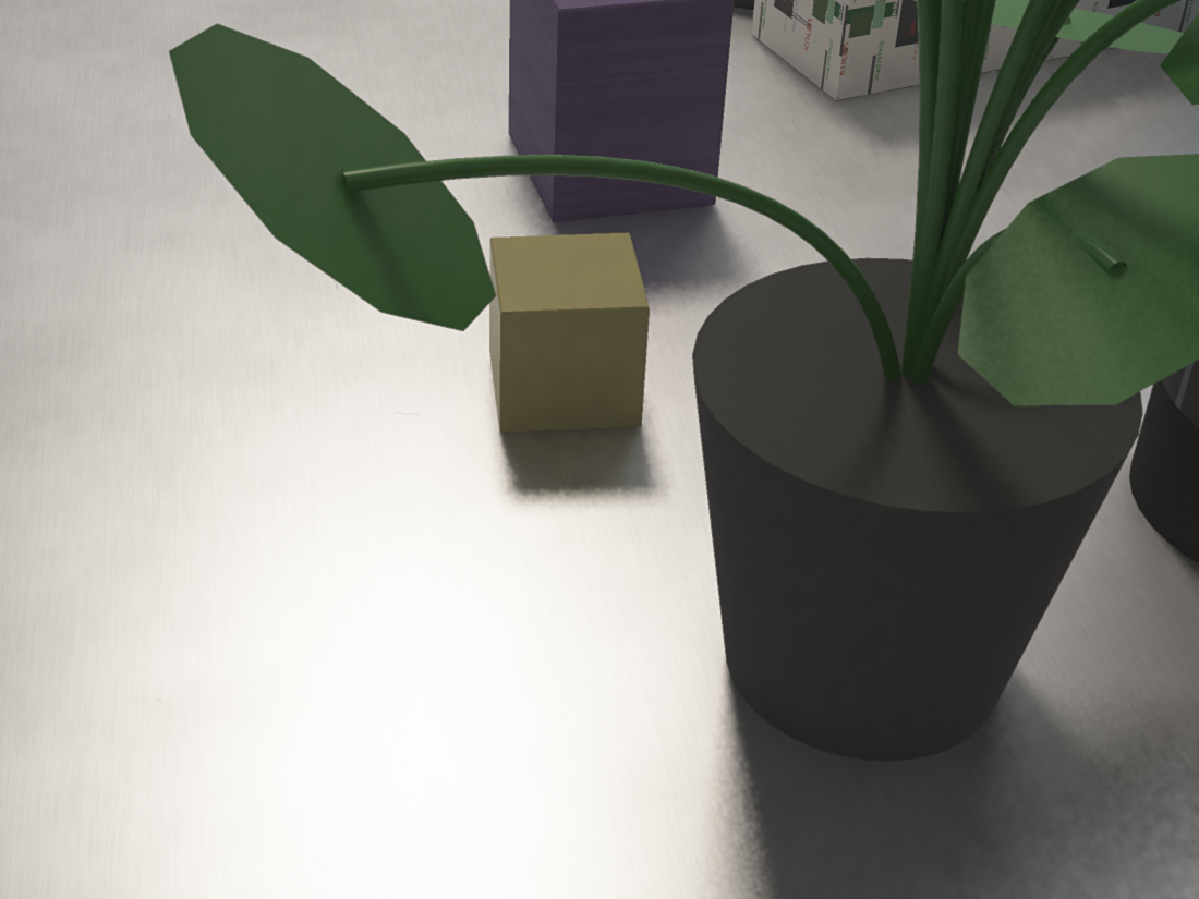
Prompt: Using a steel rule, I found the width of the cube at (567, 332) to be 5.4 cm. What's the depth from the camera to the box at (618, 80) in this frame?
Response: Depth: 69.8 cm.

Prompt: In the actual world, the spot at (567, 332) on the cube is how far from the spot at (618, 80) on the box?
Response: I get 15.5 cm.

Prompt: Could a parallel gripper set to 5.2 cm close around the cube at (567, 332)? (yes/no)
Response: no

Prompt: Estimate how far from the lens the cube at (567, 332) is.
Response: 58.9 cm from the camera.

